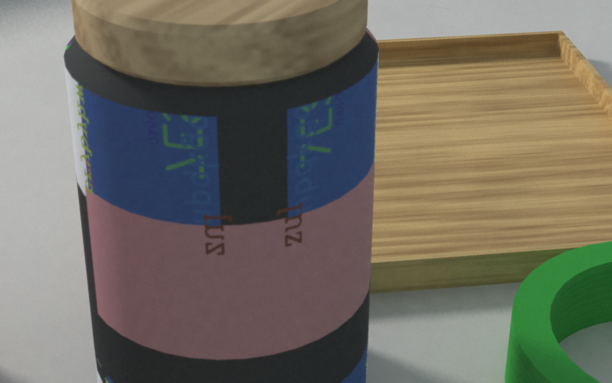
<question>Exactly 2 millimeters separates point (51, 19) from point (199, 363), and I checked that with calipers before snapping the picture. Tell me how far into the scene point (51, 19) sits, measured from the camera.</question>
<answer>approximately 618 millimeters</answer>
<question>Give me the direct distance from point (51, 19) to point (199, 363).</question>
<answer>That 2 millimeters doesn't fit this picture. I'd estimate 357 millimeters.</answer>
